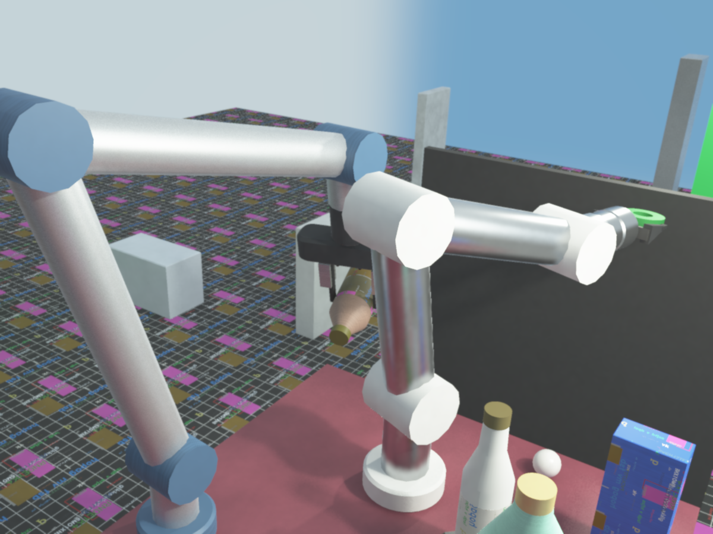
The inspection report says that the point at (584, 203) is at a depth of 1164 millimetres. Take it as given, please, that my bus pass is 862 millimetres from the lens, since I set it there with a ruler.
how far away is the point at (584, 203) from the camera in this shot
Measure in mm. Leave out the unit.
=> 1164
